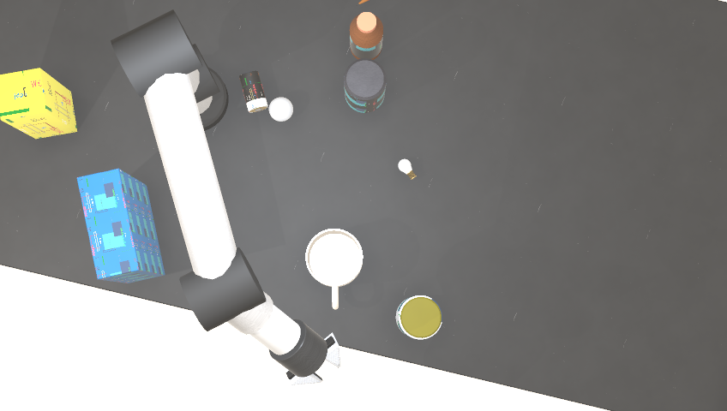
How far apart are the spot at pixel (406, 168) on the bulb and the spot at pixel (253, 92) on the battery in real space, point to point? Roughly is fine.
0.3 metres

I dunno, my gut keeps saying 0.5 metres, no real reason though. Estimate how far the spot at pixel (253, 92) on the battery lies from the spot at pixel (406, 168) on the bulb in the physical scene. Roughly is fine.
0.3 metres

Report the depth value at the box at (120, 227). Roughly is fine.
1.7 metres

